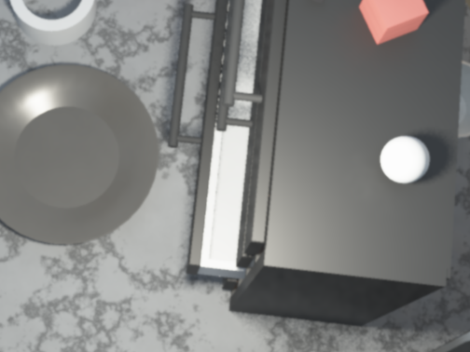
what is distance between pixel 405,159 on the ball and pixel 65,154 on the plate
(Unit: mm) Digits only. 499
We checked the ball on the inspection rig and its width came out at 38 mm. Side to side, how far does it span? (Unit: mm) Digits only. 38
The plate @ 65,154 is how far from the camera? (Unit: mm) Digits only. 1282
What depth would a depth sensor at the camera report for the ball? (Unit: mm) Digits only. 884
